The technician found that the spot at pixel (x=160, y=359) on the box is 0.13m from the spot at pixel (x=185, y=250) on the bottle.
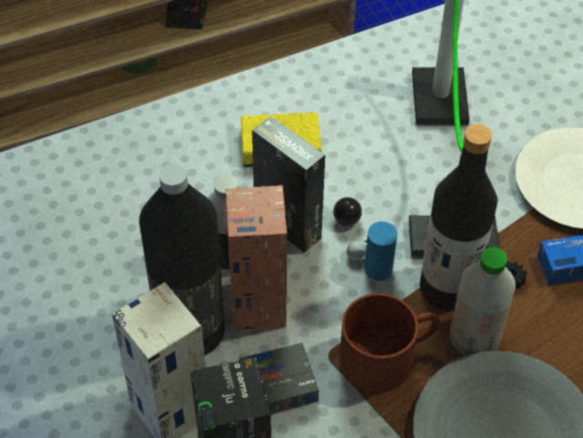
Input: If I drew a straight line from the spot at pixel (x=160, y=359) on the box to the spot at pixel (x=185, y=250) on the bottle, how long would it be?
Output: 0.13m
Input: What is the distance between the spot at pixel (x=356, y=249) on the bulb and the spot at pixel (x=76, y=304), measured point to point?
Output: 0.39m
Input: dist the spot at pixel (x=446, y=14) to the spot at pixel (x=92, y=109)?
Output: 1.34m
